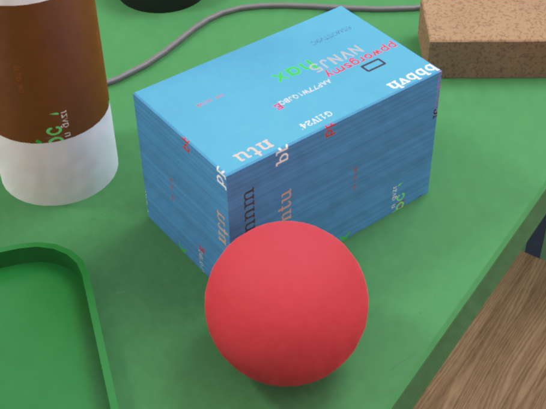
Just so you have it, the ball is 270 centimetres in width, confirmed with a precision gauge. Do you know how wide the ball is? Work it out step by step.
270 centimetres can't be right, so I'll go by the picture.
Depth ~ 40.3 cm
Opposite edges: (205, 303), (368, 303)
Span in the image = 368 - 205 = 163 px
Focal length ~ 1020 px
Real span = depth * span in the image / focal length = 40.3 * 163 / 1020 = 6.4 cm
